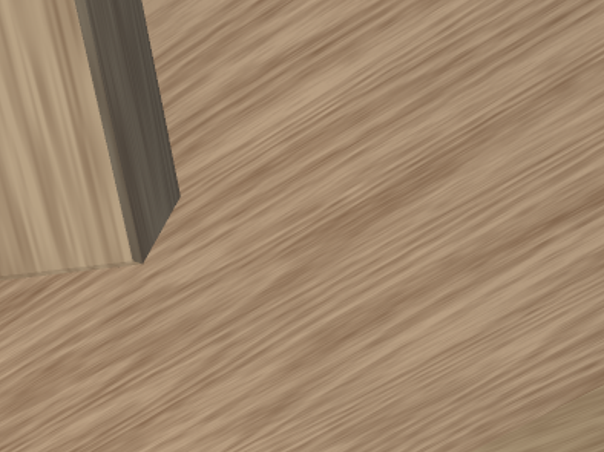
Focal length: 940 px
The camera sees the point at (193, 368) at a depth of 25.3cm.
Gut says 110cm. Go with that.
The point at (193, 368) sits 25.3cm from the camera.
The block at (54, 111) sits 18.1cm from the camera.
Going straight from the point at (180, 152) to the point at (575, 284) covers 10.5cm.
